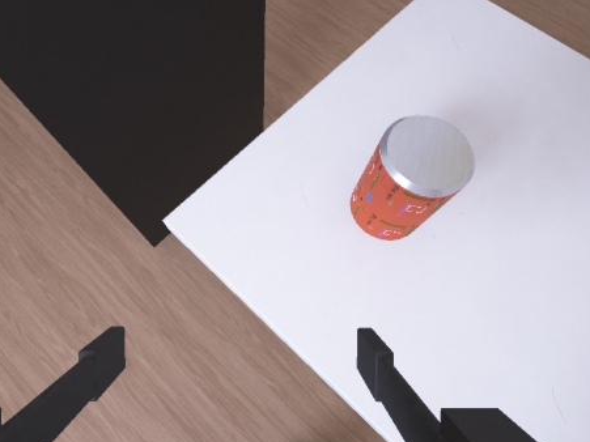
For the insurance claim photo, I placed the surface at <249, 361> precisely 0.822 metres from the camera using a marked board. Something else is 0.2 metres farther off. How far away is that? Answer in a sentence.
Going by the figure you gave, it's 1.022 metres.
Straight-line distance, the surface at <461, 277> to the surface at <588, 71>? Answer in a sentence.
It comes to 0.254 metres.
